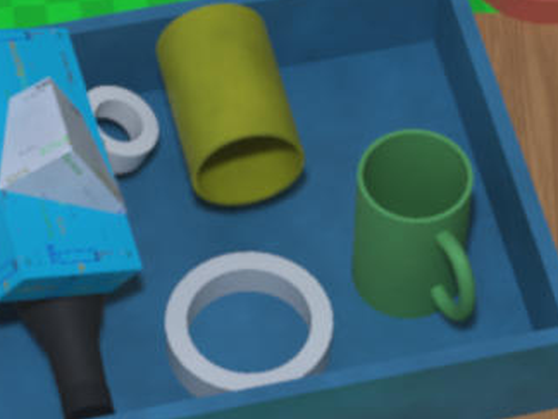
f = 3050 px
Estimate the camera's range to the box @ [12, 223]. Depth: 1.76 metres.
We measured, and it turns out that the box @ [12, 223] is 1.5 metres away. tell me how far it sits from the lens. No need to estimate: it's 1.5 metres.
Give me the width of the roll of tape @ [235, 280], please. 0.09 metres
